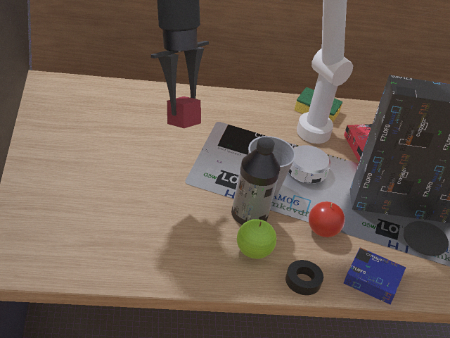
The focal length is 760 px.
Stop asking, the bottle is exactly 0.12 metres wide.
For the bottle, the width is 0.12 metres.
